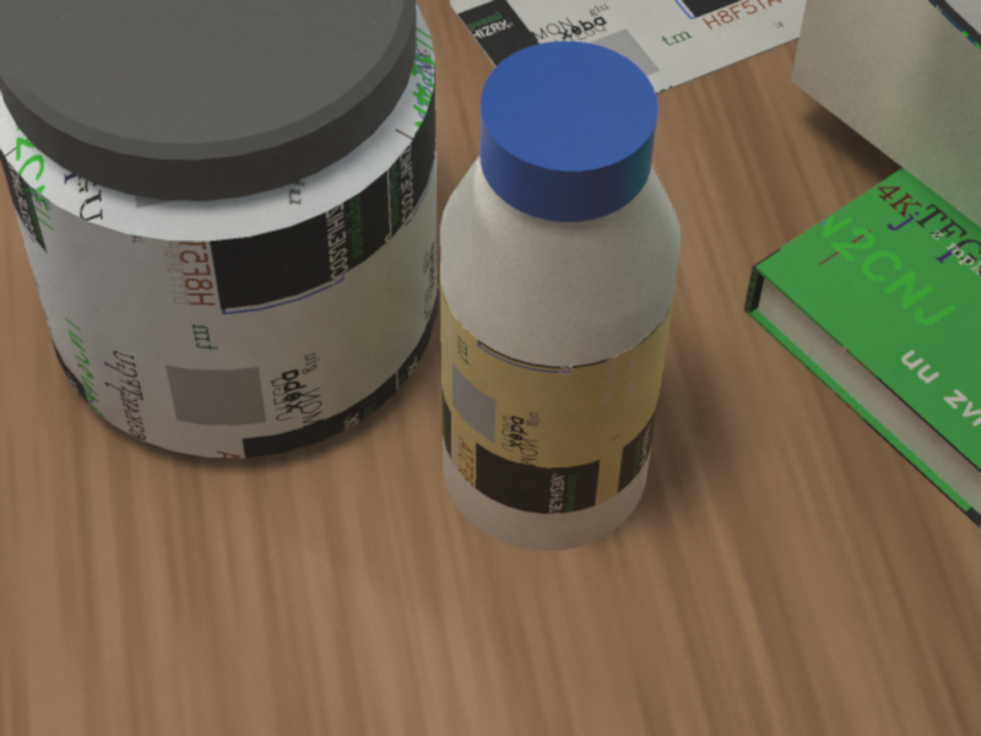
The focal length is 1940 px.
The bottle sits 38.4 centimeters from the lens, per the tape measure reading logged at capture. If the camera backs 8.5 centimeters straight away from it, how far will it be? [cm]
It works out to 46.9 centimeters.
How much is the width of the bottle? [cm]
4.9 centimeters wide.
